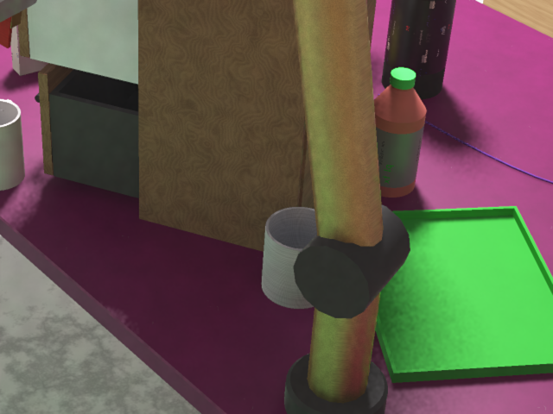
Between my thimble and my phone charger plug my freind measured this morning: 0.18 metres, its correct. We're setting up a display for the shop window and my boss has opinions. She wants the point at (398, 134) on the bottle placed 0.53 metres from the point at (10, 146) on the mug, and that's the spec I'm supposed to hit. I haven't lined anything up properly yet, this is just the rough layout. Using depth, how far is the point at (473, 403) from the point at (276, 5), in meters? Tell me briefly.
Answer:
0.46 metres or so.
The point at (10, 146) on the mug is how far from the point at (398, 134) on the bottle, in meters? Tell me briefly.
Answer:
It's about 0.47 metres.
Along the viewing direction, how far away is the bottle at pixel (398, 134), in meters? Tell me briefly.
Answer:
The camera is 1.5 metres from the bottle at pixel (398, 134).
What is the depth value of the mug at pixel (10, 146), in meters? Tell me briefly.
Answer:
It's 1.49 metres away.
